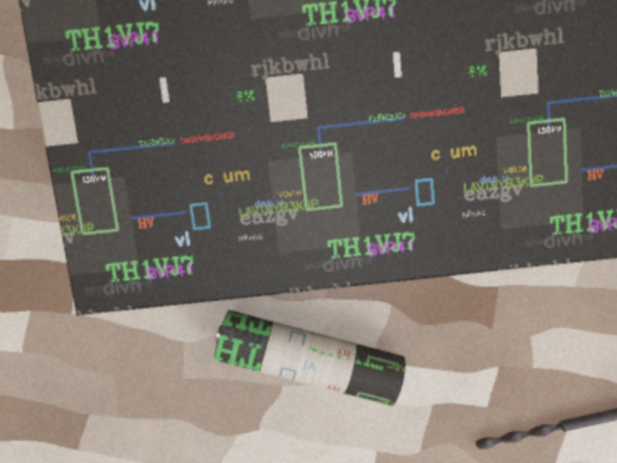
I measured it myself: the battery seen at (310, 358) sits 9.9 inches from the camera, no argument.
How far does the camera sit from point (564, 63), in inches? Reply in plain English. The range from the camera to point (564, 63) is 6.9 inches.
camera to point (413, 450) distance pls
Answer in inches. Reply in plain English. Relative to the camera, point (413, 450) sits at a depth of 11 inches.
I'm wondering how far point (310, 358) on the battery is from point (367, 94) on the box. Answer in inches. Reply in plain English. Taking depth into account, point (367, 94) on the box and point (310, 358) on the battery are 4.6 inches apart.
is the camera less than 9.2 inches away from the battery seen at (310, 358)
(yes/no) No.
